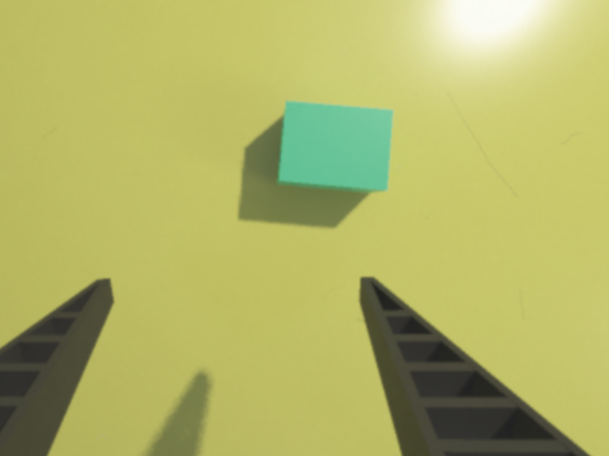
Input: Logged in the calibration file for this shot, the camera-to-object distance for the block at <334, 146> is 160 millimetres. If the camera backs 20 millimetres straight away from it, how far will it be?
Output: 180 millimetres
